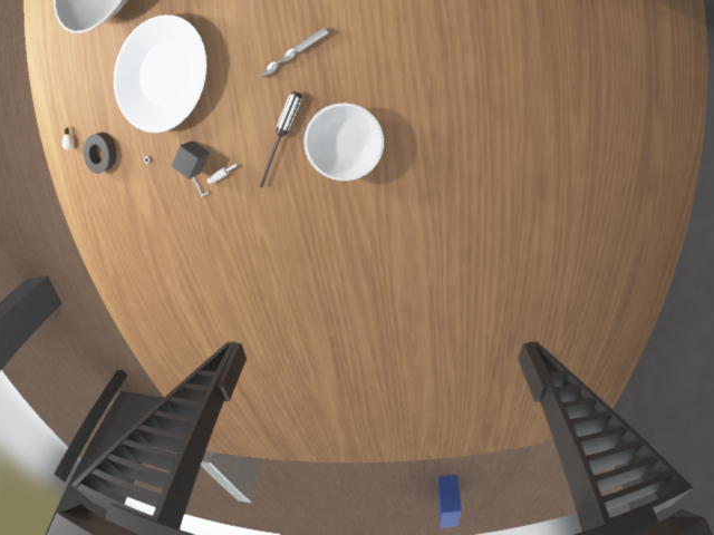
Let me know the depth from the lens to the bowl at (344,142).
37.5 centimetres, roughly.
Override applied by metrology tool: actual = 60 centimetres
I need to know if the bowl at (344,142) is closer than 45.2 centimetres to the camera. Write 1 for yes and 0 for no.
0
